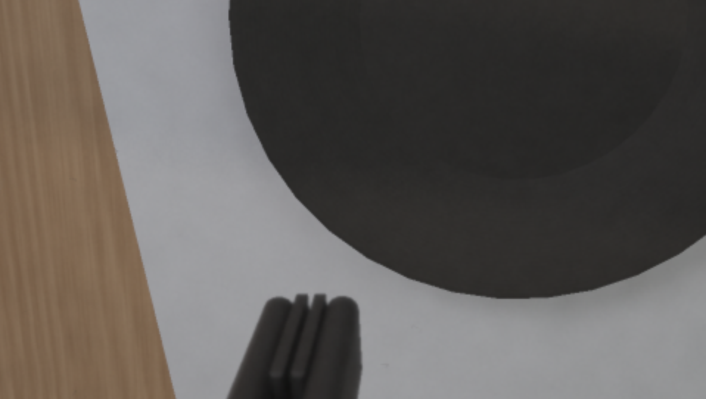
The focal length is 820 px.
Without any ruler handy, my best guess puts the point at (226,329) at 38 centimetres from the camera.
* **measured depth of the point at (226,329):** 39.9 centimetres
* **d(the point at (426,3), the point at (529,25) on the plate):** 4.3 centimetres
